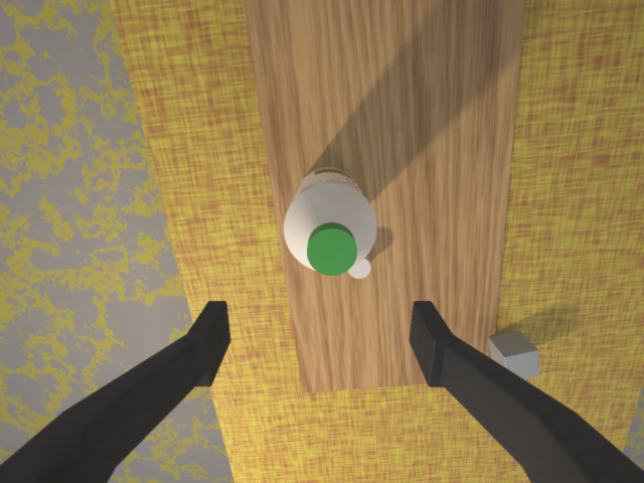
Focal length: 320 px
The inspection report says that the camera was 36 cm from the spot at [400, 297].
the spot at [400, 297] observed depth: 36 cm.
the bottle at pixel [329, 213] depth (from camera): 20.1 cm.
